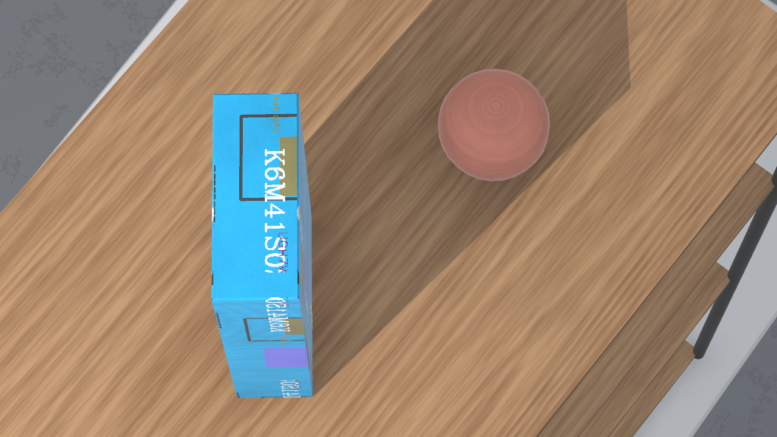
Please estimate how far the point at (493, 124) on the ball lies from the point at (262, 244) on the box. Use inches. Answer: 7.6
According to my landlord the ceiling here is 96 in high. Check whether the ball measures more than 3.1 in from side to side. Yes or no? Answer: no
